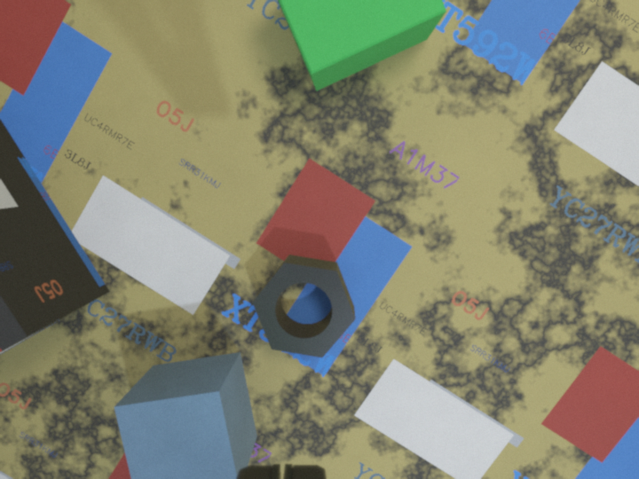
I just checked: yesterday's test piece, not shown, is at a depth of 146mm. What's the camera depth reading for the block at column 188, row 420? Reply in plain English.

The camera is 204mm from the block at column 188, row 420.

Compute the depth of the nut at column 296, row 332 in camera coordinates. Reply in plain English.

227mm from the camera.

